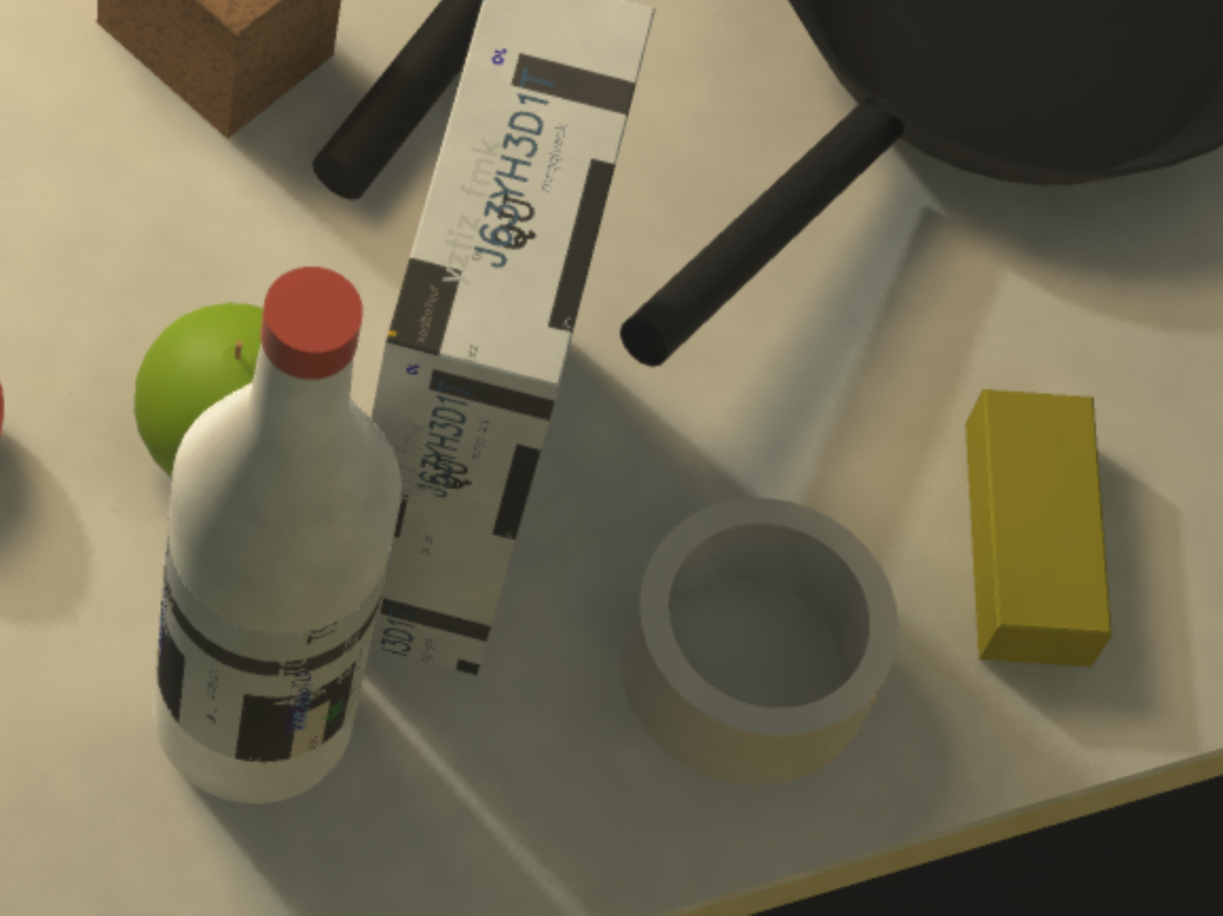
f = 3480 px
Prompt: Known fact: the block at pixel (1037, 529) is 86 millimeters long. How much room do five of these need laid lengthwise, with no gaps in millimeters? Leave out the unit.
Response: 430

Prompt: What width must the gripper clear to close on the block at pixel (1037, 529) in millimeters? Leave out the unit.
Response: 40

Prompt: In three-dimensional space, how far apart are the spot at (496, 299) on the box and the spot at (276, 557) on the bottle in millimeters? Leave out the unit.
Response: 89

